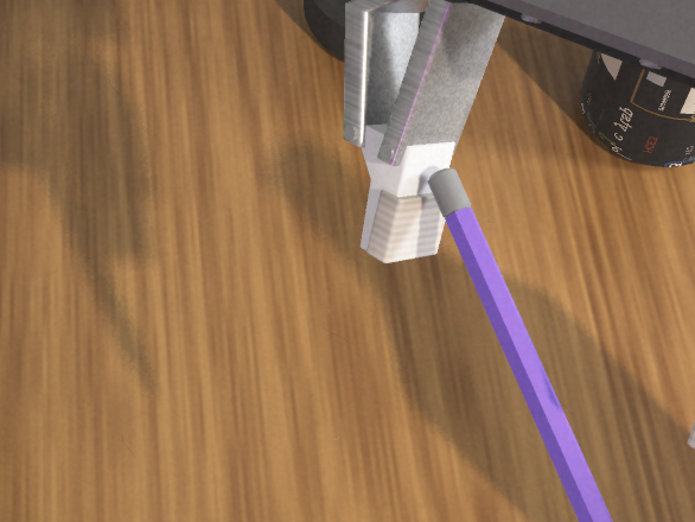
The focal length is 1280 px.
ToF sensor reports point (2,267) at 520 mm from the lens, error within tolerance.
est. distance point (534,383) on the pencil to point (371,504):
202 mm
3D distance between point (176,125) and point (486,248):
285 mm
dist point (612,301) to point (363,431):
116 mm
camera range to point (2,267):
520 mm
